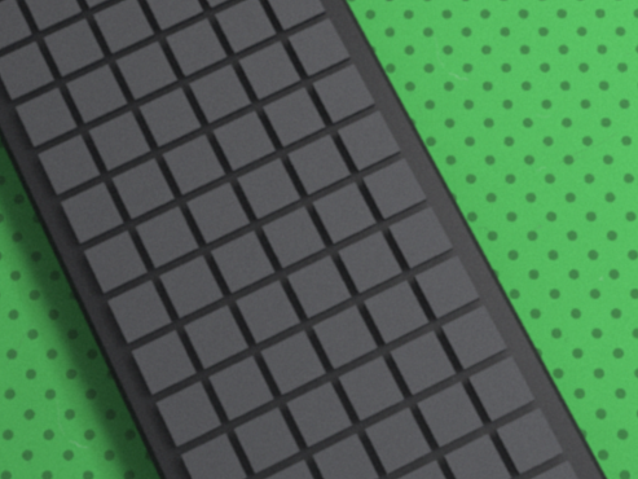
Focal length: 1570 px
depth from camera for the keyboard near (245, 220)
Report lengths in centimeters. 52.8
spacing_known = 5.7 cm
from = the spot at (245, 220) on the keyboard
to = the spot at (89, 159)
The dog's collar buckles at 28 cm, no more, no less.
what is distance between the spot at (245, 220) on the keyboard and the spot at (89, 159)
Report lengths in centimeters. 5.7
